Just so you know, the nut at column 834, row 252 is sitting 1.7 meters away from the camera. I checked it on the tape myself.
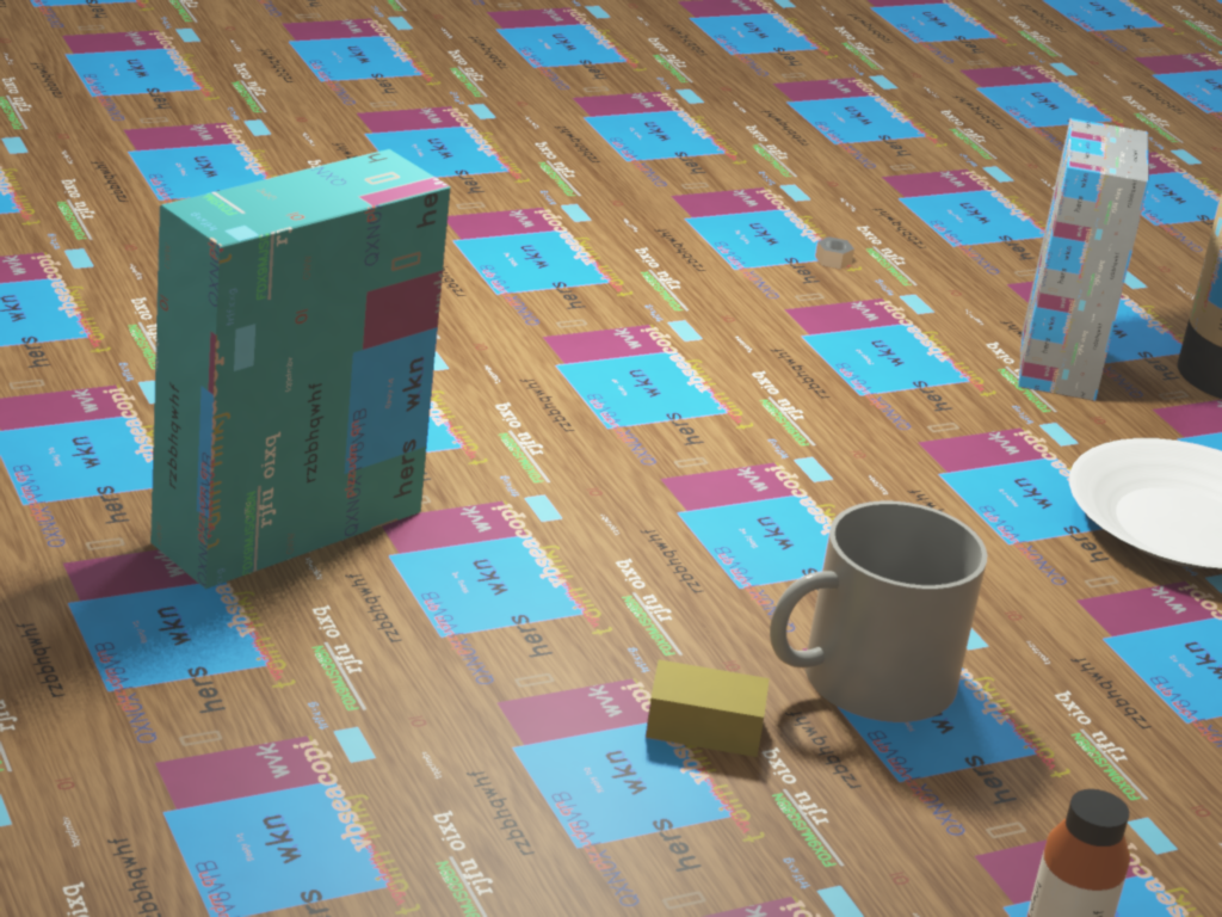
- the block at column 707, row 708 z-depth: 1.2 meters
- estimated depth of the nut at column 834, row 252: 1.7 meters
